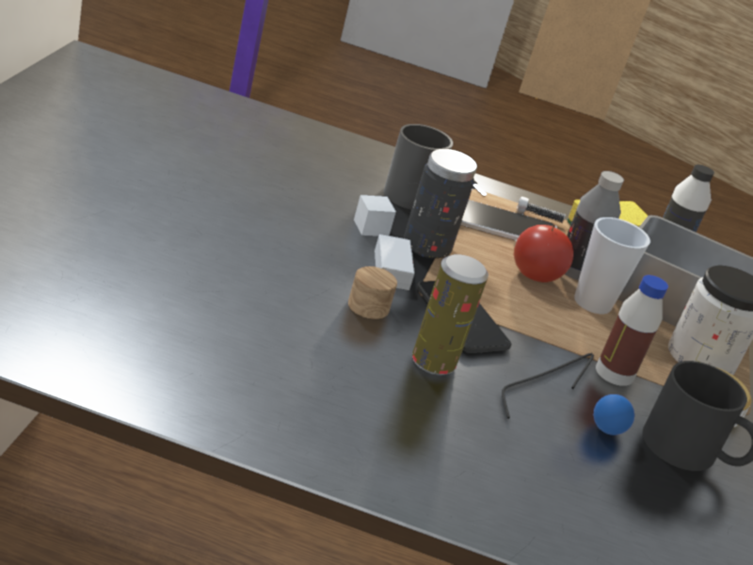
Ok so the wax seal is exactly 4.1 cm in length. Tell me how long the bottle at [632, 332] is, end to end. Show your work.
Distance ≈ 127.3 cm
Edges: (610, 382), (657, 277)
Size in pixels = √((657 - 610)² + (382 - 277)²) = 115 px
Focal length ≈ 1090 px
Actual size = distance × size in pixels / focal length = 127.3 × 115 / 1090 = 13.4 cm
